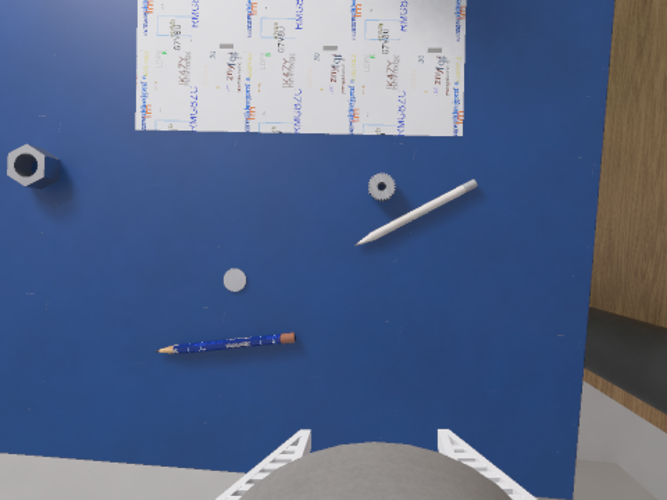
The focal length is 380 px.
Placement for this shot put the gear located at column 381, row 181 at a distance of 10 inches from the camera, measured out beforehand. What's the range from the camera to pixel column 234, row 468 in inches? 10.9 inches
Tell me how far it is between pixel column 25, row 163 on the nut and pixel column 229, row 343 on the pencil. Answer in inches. 7.4 inches
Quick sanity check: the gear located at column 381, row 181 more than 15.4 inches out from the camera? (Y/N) N
